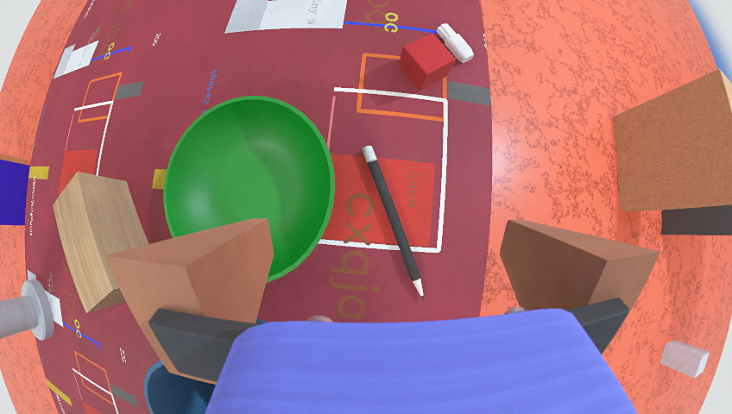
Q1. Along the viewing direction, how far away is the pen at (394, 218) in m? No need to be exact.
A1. 0.21

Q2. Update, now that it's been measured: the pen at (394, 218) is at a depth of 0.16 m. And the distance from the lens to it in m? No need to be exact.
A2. 0.16

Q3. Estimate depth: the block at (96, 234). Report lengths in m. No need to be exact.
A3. 0.12

